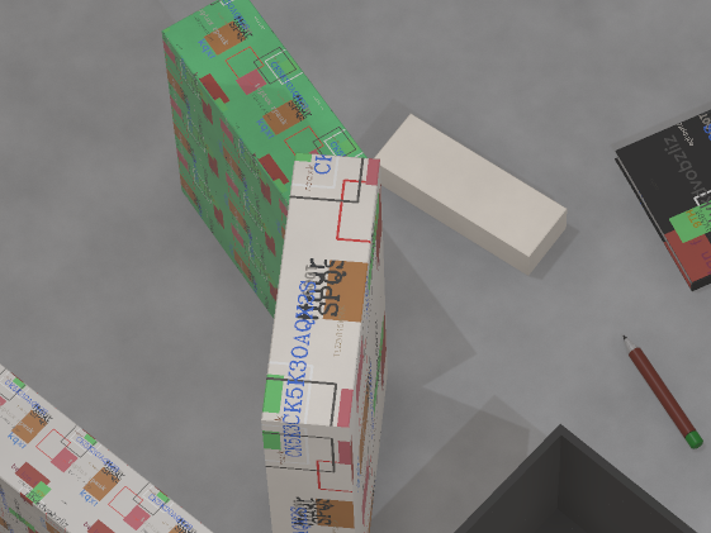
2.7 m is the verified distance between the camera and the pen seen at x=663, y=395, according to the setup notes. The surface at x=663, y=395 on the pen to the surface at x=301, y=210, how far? 0.37 m
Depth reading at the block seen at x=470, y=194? It's 2.75 m away.
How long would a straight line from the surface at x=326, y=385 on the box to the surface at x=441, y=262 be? It comes to 0.39 m.
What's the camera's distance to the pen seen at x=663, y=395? From what you told me, 2.7 m.
